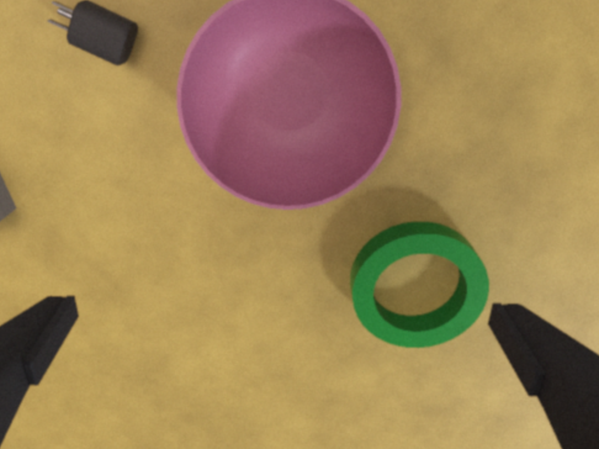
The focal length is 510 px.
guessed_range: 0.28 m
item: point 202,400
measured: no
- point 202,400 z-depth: 0.51 m
